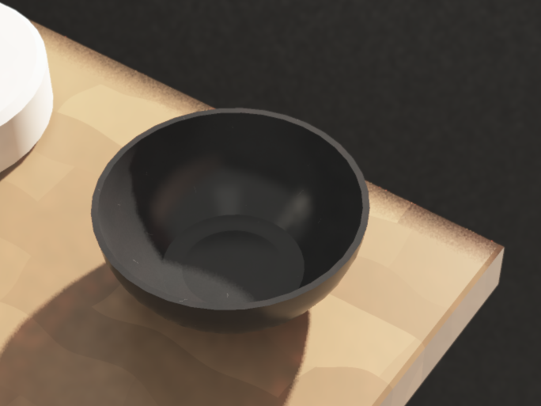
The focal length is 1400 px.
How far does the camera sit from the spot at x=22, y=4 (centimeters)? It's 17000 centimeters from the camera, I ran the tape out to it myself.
I think there's been a mix-up: it looks like 103.2 centimeters, not 17000 centimeters.
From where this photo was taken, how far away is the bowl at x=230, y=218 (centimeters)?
64.6 centimeters.
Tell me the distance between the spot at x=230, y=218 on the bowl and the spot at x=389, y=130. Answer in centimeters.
25.3 centimeters.
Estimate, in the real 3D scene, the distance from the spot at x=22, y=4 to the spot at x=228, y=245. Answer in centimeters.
46 centimeters.
